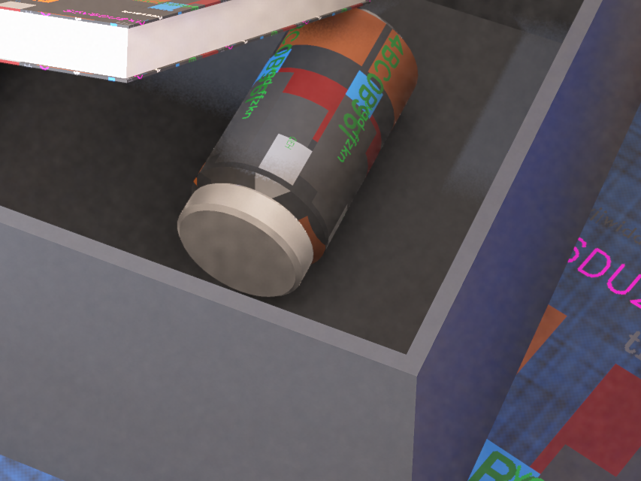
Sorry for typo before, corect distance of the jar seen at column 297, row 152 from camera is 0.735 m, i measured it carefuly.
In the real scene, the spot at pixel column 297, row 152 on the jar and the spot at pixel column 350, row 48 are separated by 0.057 m, point to point.
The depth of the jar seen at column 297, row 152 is 0.735 m.
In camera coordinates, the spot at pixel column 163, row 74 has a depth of 0.835 m.
